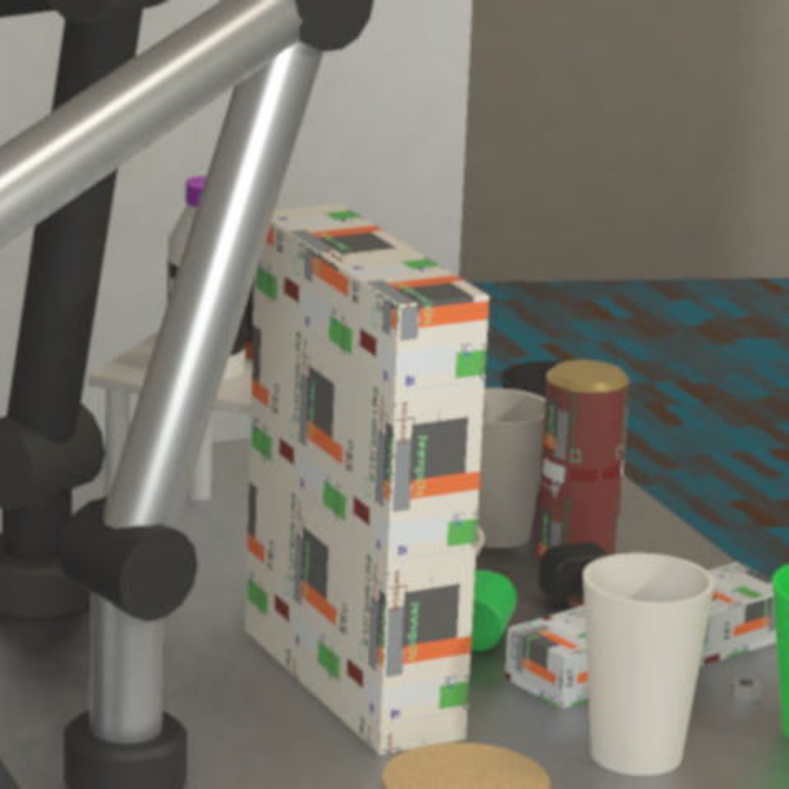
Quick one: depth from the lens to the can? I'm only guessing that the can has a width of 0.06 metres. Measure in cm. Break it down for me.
Actual size: about 5.1 cm
Edges: (543, 458), (622, 463)
Size in pixels = sqrt((622 - 543)^2 + (463 - 458)^2) = 79 px
Focal length: about 3350 px
Distance = focal length * actual size / size in pixels = 3350 * 5.1 / 79 = 216.3 cm
